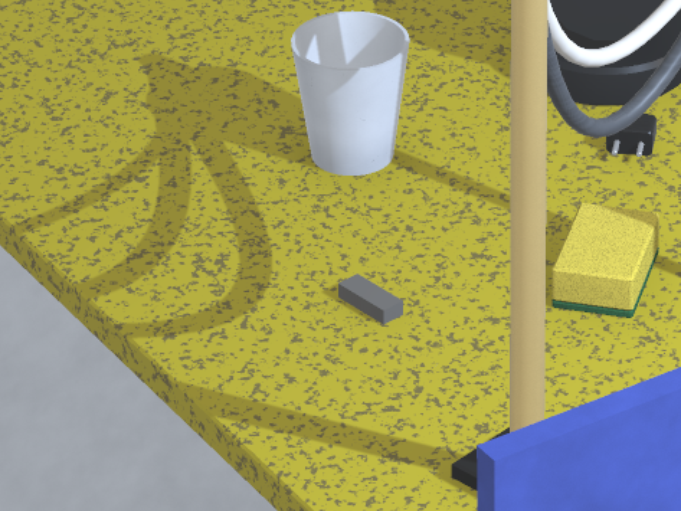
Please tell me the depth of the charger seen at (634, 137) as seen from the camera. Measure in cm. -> 338
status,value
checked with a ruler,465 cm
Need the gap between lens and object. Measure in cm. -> 465
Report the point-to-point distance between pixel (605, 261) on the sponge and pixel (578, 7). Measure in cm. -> 40
